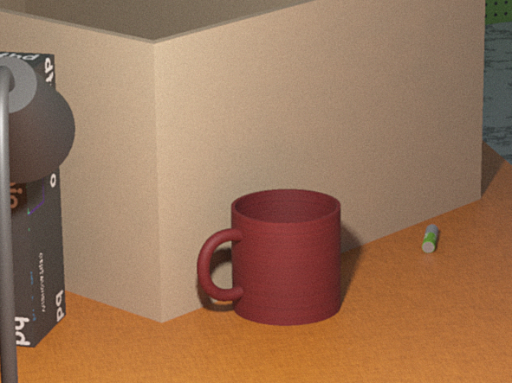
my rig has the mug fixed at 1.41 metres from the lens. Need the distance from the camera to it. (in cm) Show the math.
Depth = 141.0 cm, as given
No estimate is needed, so the answer is 141.0 cm.
